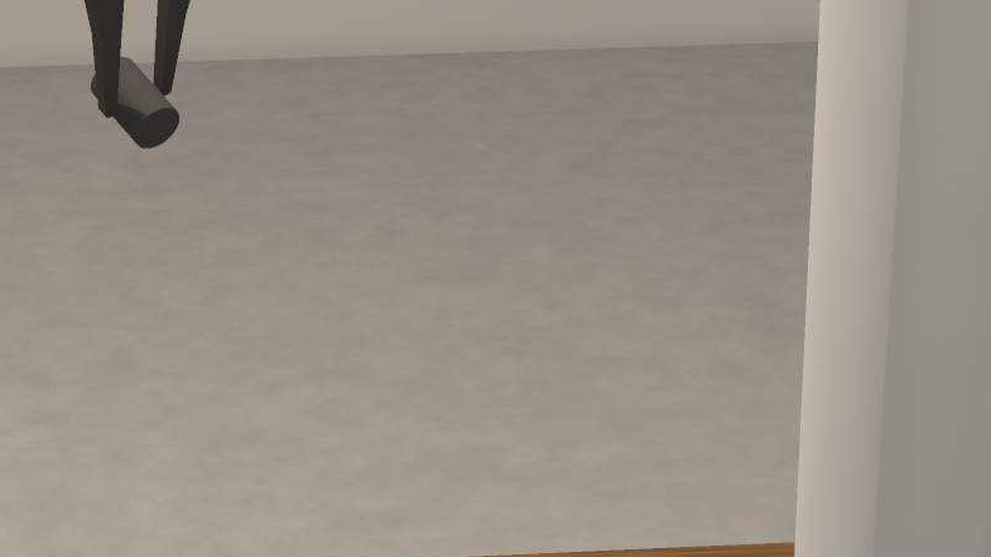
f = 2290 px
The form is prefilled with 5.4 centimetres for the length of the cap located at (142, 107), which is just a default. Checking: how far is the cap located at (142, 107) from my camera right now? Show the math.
Actual size ~ 2.8 cm
Opposite edges: (118, 84), (167, 139)
Apparent size = sqrt((167 - 118)**2 + (139 - 84)**2) = 74 px
Depth = focal length * actual size / apparent size = 2290 * 2.8 / 74 = 86.6 cm
